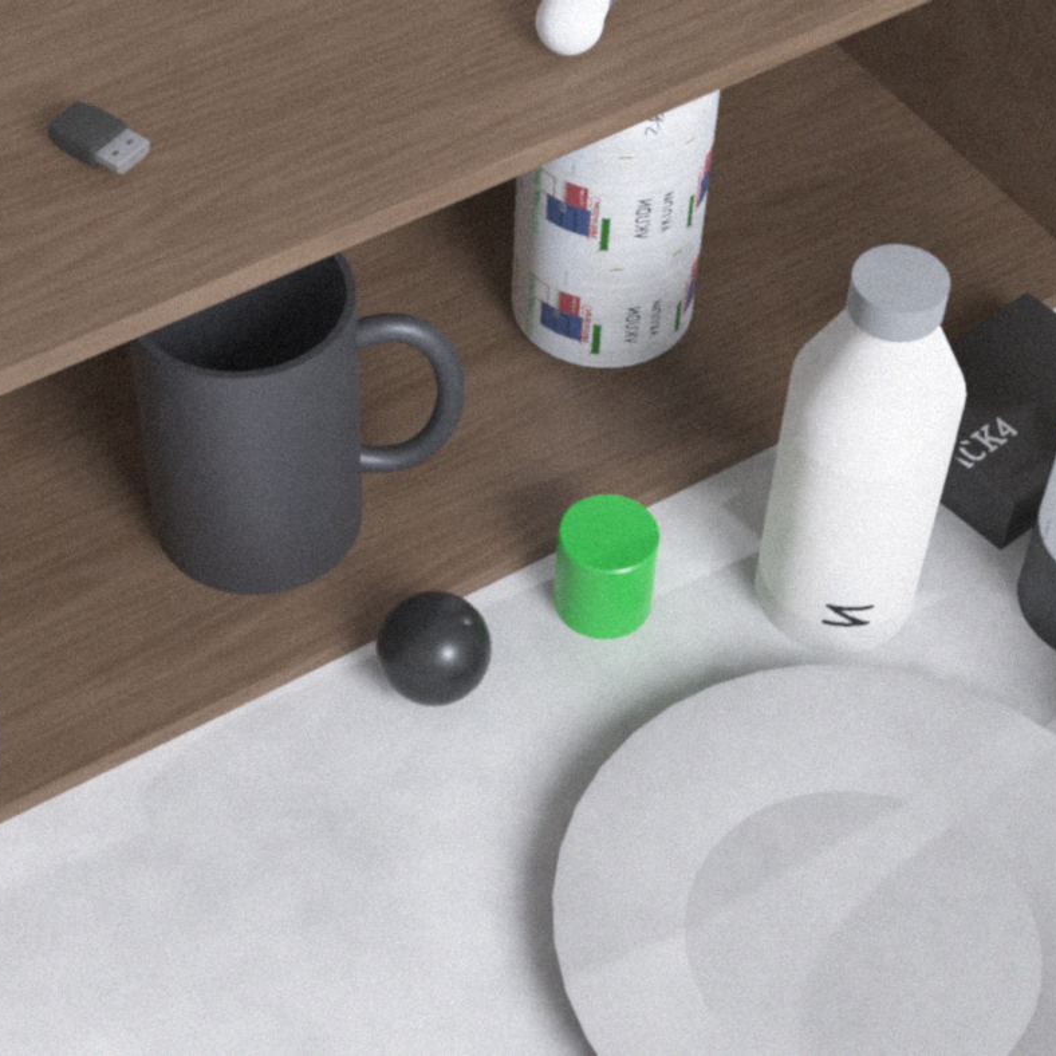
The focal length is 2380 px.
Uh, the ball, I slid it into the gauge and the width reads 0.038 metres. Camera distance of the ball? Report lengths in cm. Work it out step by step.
True size ~ 3.8 cm (as stated)
Edges: (377, 647), (491, 647)
Size in the image = 491 - 377 = 114 px
Depth = focal length * true size / size in the image = 2380 * 3.8 / 114 = 79.3 cm
